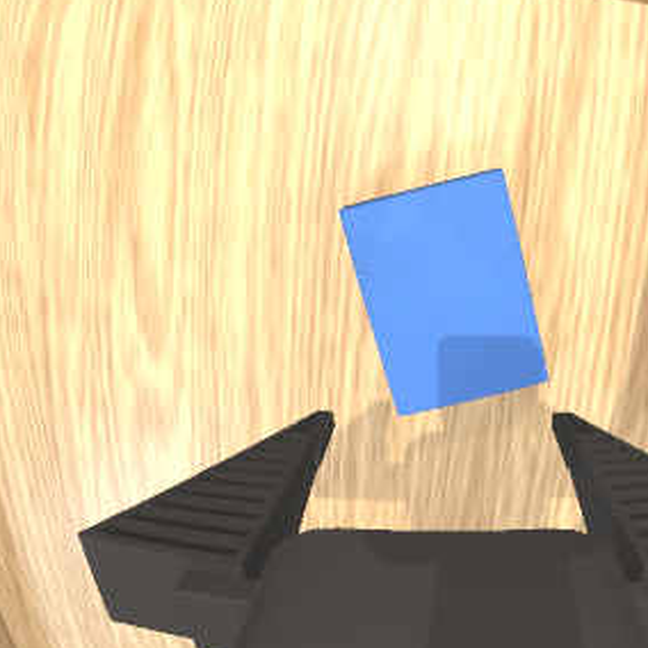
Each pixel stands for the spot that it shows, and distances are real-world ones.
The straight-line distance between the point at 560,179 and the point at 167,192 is 0.21 meters.
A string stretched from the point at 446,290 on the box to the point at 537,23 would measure 0.15 meters.
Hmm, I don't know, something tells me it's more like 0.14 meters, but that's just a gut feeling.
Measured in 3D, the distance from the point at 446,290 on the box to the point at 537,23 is 0.15 meters.
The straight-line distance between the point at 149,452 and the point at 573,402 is 0.27 meters.
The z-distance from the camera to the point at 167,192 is 0.31 meters.
